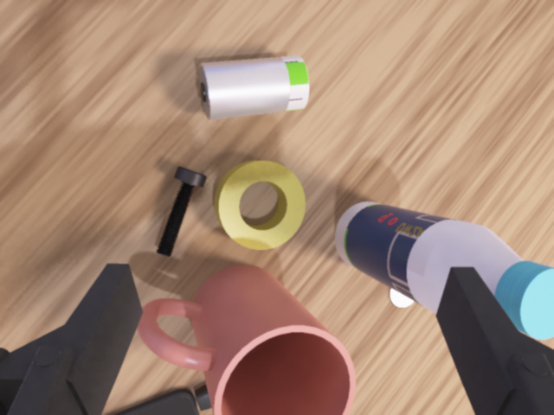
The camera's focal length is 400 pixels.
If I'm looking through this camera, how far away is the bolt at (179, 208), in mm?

roughly 245 mm

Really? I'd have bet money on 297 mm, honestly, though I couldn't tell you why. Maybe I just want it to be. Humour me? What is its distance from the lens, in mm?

roughly 245 mm

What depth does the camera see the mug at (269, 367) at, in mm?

roughly 258 mm

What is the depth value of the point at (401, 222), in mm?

roughly 233 mm

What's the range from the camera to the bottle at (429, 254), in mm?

roughly 197 mm

